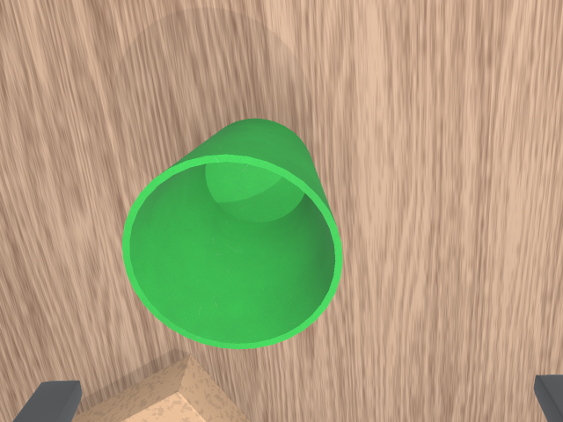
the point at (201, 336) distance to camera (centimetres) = 26
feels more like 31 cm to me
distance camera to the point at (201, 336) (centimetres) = 26
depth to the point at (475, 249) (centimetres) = 35
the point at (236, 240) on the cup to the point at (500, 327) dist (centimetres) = 17
